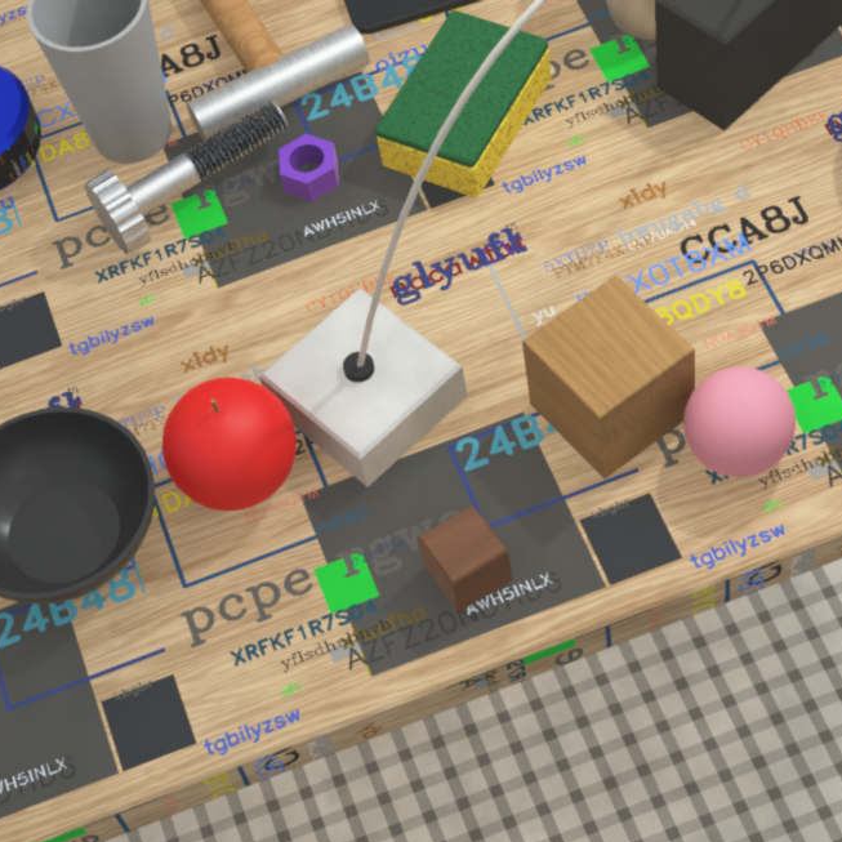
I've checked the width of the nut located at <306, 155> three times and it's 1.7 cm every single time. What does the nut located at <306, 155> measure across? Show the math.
True size ≈ 1.7 cm (from the question)
There's nothing to calculate: the width is 1.7 cm.
